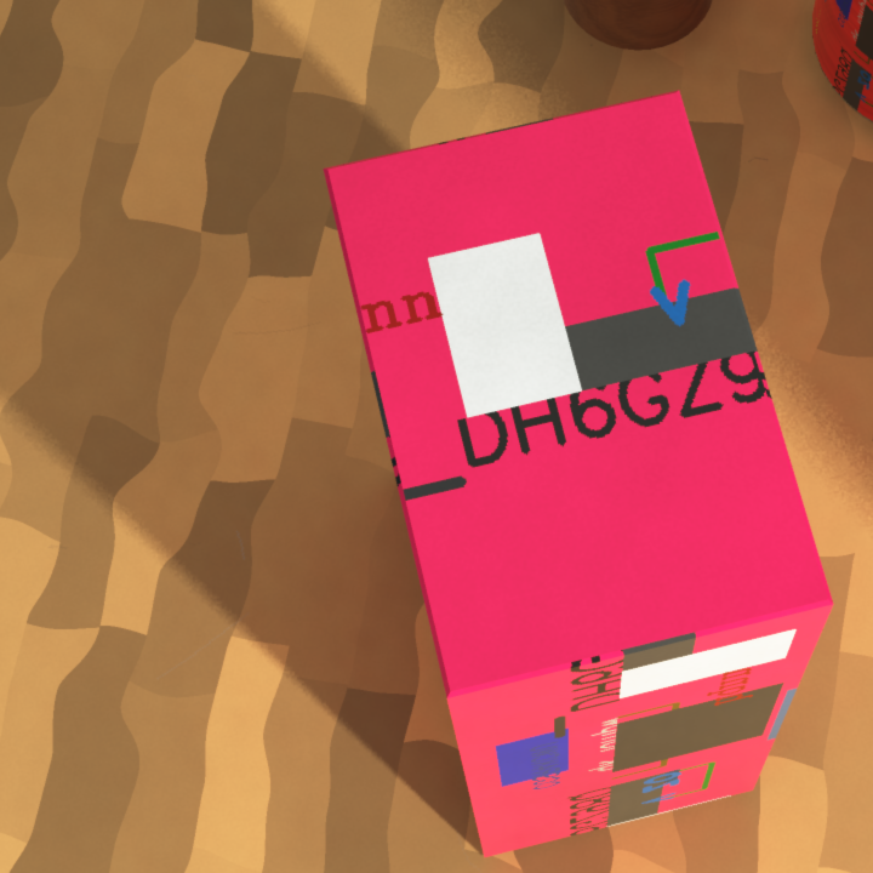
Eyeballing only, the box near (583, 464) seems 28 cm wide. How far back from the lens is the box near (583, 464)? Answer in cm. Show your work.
Physical span ≈ 6.5 cm
Endpoints: (404, 512), (778, 424)
Apparent span = √((778 - 404)² + (512 - 424)²) = 384 px
Focal length ≈ 2150 px
Depth = focal length × physical span / apparent span = 2150 × 6.5 / 384 = 36.4 cm
